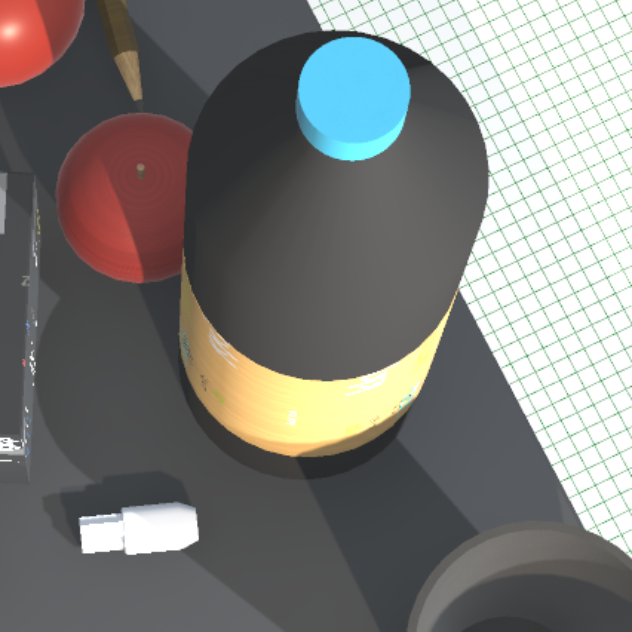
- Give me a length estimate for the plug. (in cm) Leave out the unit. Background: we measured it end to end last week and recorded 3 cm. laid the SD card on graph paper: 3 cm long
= 3
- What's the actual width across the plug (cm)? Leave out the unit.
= 1.2
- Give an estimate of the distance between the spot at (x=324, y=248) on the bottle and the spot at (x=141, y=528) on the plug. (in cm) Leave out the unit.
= 18.9
